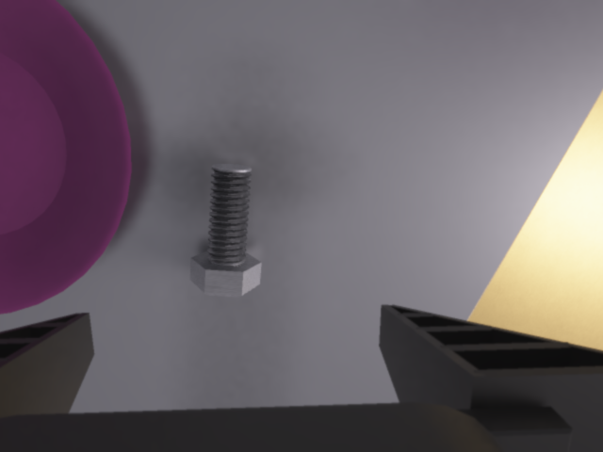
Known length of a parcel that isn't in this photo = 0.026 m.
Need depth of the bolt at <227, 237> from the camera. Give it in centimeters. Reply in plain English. The bolt at <227, 237> has a depth from the camera of 21.5 centimeters.
